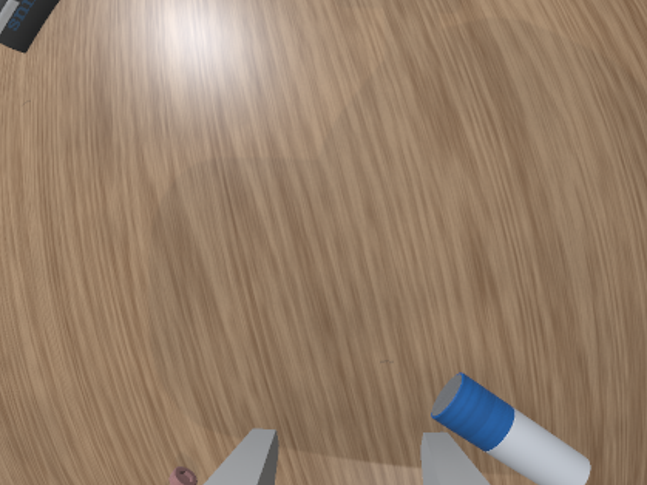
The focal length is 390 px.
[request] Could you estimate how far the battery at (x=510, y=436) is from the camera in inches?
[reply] about 3.2 inches
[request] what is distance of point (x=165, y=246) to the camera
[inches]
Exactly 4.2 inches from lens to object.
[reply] 4.2 inches
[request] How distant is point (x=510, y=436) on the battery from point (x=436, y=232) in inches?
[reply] about 2 inches
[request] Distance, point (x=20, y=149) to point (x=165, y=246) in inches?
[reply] about 3.6 inches
